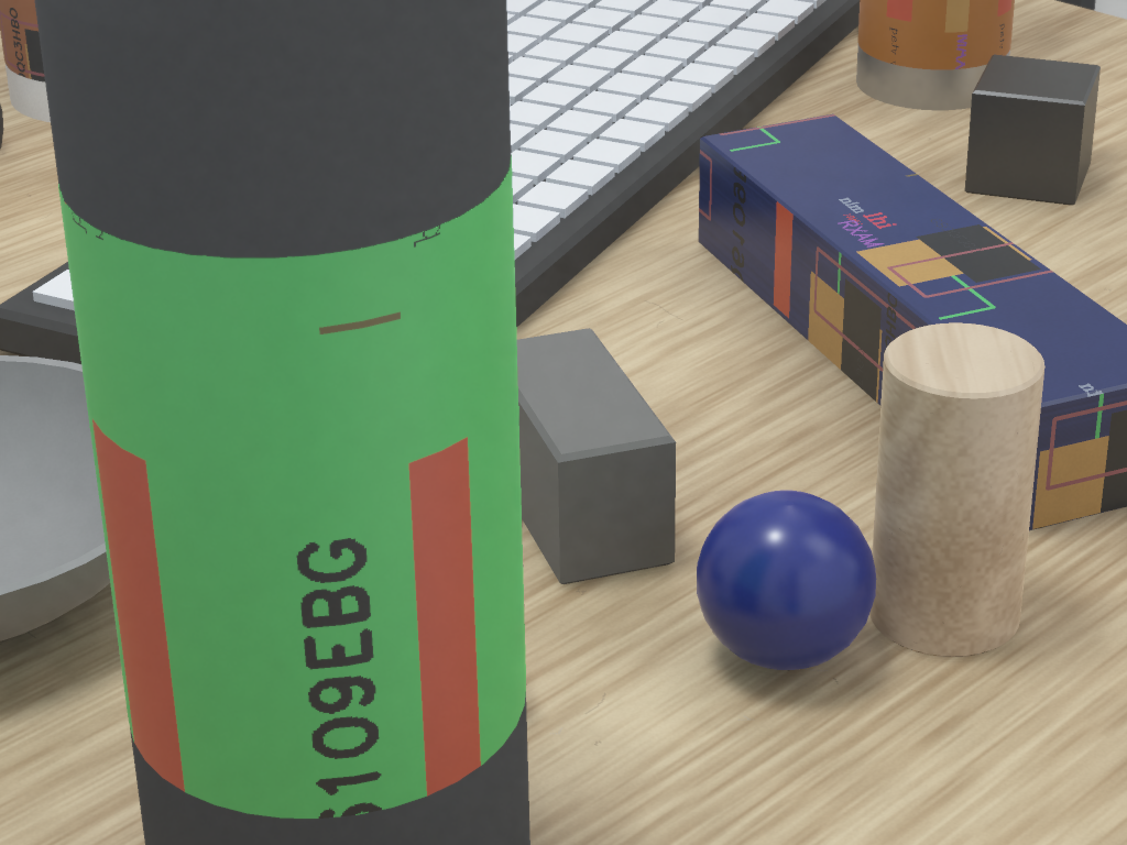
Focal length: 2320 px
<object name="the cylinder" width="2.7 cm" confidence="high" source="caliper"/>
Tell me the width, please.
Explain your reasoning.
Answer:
Actual size = 2.7 cm, as given
No estimate is needed, so the answer is 2.7 cm.
